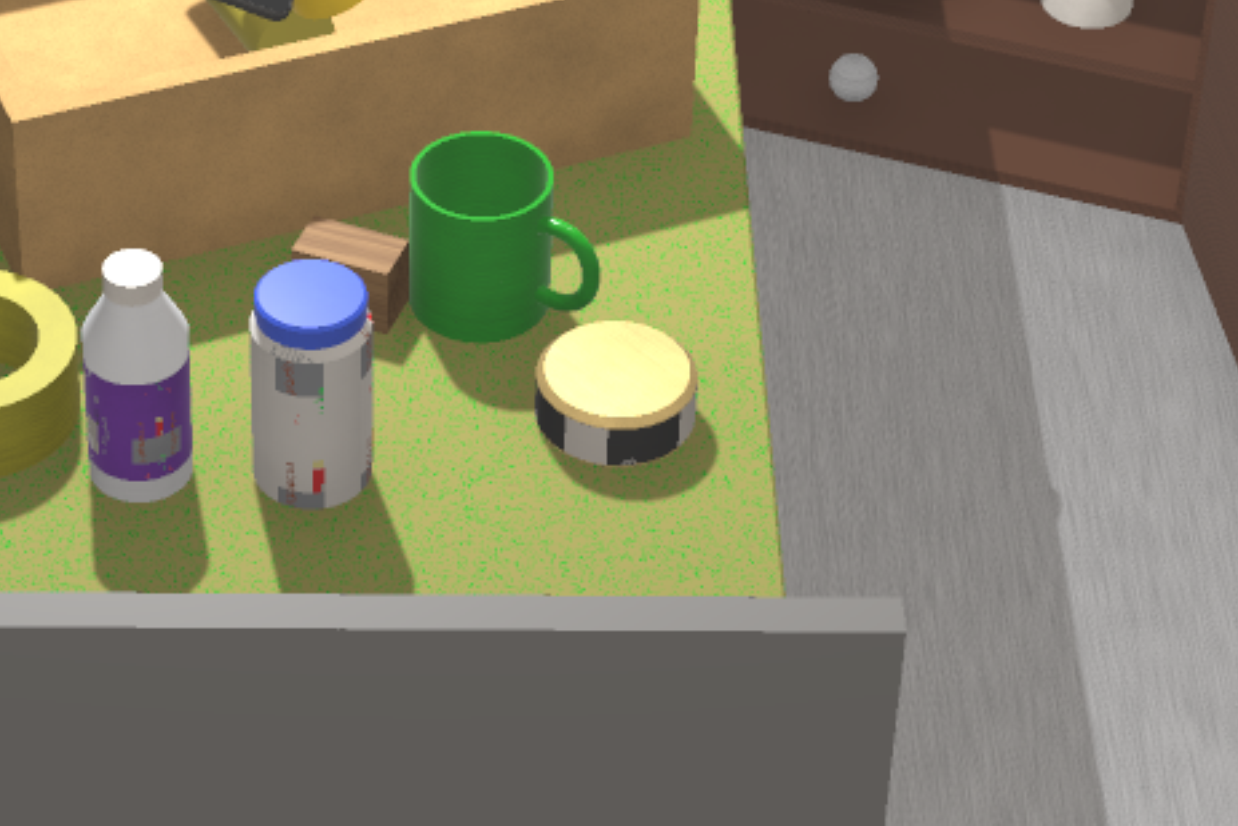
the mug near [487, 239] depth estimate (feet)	7.3
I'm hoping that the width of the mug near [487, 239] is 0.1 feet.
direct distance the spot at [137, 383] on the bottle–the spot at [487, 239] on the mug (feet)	0.7
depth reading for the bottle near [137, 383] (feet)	7
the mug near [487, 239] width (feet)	0.3
